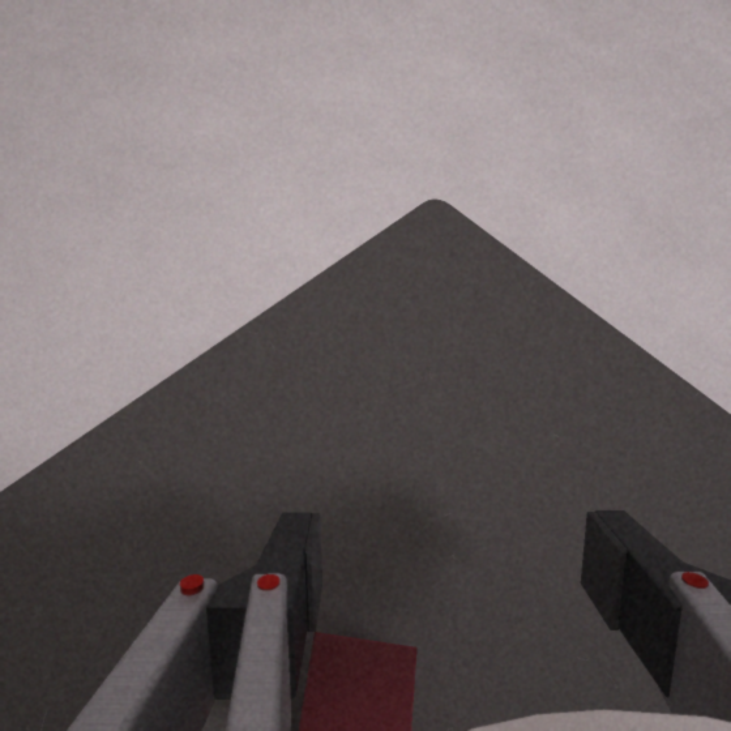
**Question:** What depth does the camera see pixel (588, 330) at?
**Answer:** around 215 mm

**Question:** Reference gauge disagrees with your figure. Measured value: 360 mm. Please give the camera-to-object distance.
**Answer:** 360 mm

